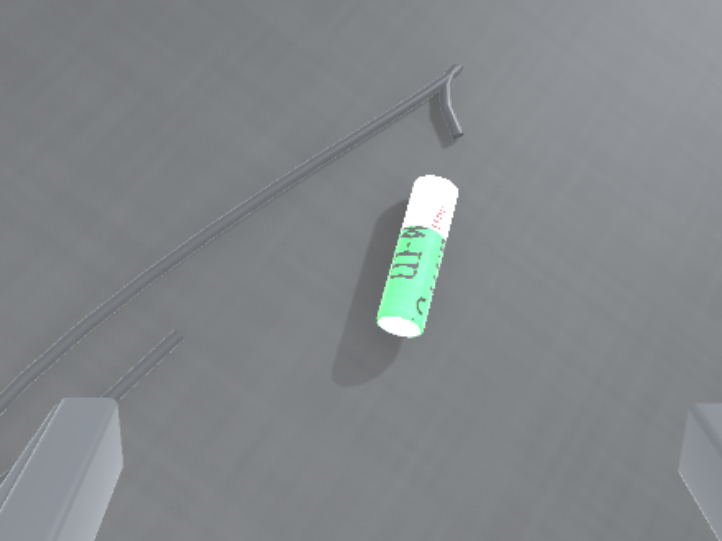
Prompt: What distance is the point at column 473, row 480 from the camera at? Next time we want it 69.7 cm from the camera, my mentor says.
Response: The camera is 27.1 cm from the point at column 473, row 480.

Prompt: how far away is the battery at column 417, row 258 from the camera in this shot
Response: I'd estimate 27.7 cm.

